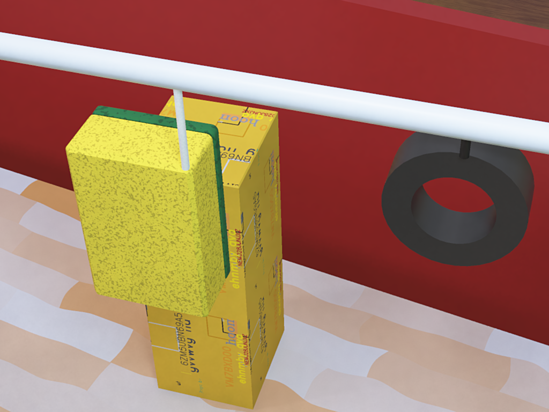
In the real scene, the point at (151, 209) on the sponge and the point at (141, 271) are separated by 4 cm, point to point.
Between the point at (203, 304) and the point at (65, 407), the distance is 25.8 cm.
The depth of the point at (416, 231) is 39.5 cm.
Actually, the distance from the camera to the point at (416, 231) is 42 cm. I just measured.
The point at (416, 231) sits 42 cm from the camera.
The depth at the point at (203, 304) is 49.2 cm.
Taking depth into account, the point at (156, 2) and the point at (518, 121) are 54.1 cm apart.
